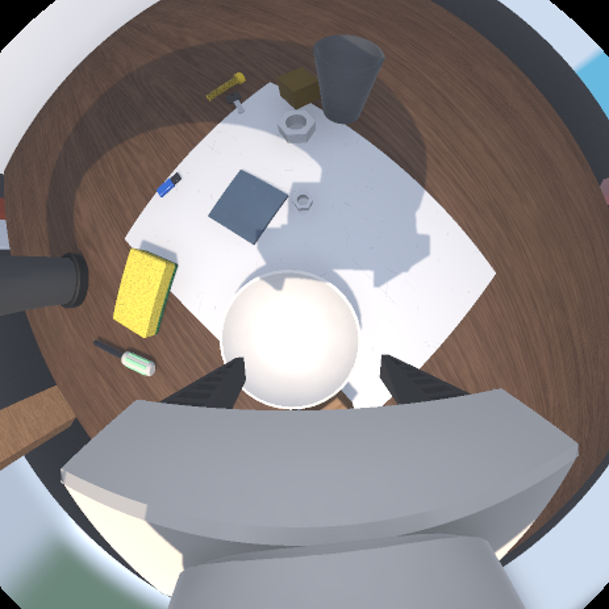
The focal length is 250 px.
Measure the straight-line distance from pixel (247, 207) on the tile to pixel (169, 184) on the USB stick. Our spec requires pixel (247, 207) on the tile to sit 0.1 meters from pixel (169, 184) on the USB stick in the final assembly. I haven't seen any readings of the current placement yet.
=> Roughly 0.118 meters
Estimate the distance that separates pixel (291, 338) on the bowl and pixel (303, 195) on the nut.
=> Roughly 0.158 meters
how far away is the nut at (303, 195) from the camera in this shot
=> Roughly 0.258 meters
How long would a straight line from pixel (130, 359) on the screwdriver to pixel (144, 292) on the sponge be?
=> Roughly 0.099 meters
